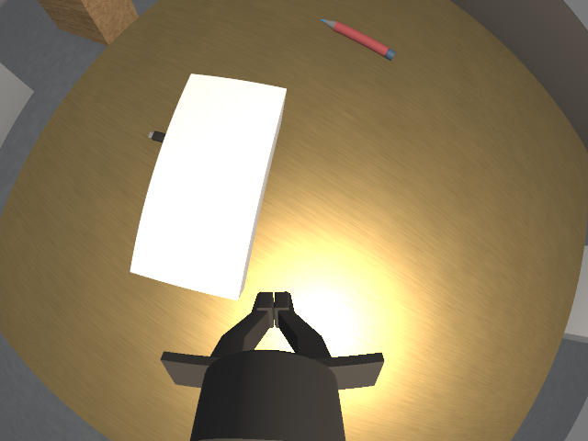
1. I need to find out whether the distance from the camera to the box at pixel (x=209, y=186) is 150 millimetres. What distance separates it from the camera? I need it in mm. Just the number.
212
